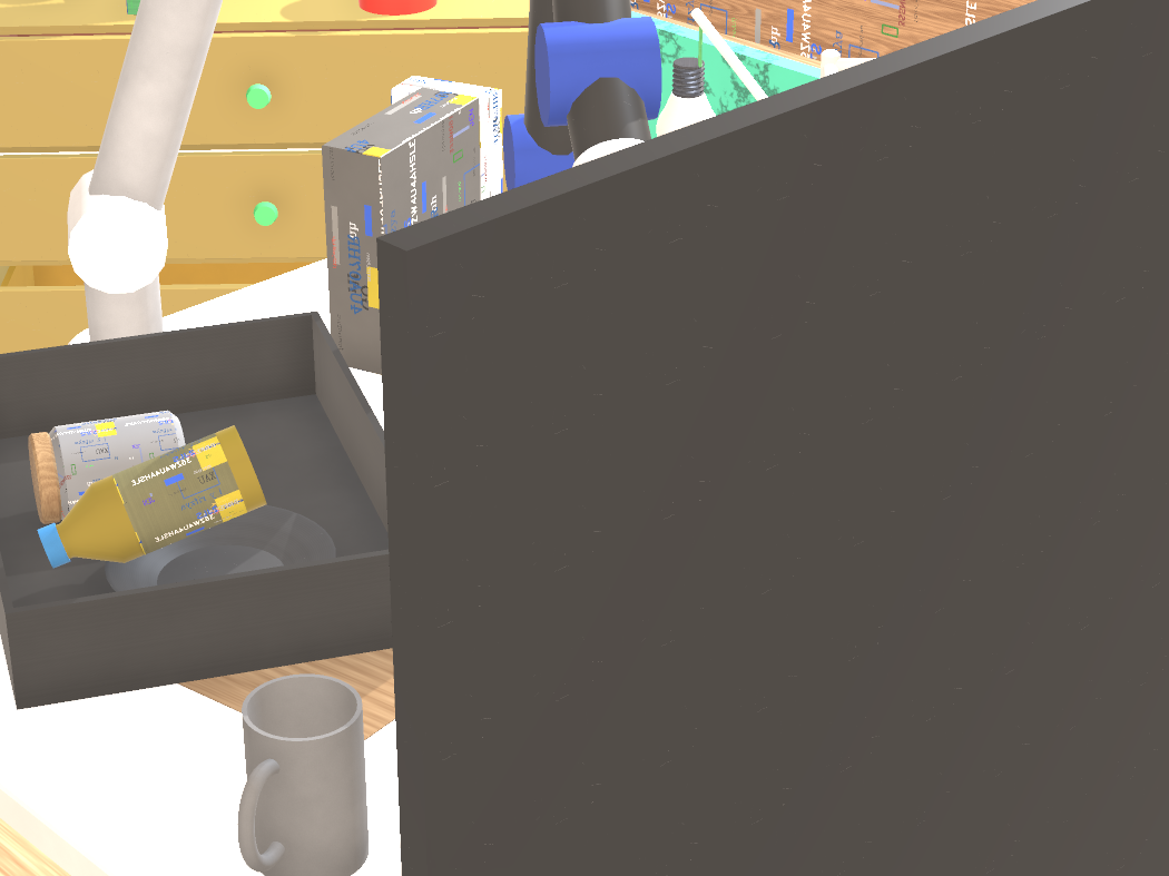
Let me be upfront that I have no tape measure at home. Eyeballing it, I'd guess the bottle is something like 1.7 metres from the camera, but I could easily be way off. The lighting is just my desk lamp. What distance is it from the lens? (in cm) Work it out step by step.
Actual span ≈ 15.8 cm
Edge pixels: (45, 549), (251, 464)
Span in the image = √((251 - 45)² + (549 - 464)²) = 223 px
Focal length ≈ 2520 px
Depth = focal length × actual span / span in the image = 2520 × 15.8 / 223 = 178.5 cm
